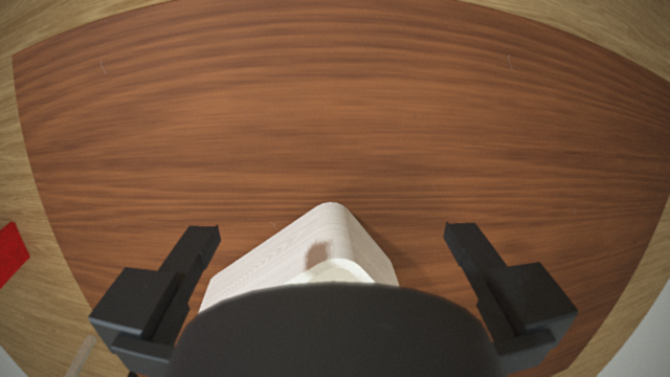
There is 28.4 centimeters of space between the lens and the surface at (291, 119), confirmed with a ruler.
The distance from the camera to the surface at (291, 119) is 28.4 centimeters.
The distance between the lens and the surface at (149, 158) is 28.8 centimeters.
